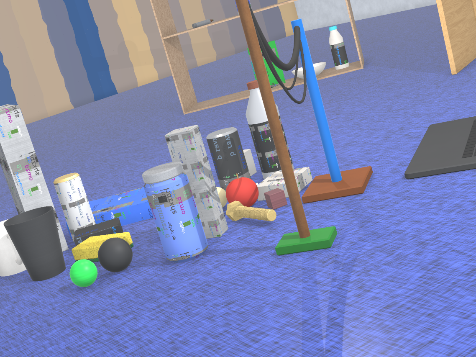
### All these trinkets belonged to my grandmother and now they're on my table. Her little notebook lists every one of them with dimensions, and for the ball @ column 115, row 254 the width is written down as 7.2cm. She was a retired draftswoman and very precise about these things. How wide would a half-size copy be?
Going by the figure you gave, it's 3.6cm.

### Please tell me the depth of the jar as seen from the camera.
That's 149.5cm.

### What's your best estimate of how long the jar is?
20.5cm.

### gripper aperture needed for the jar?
9.1cm

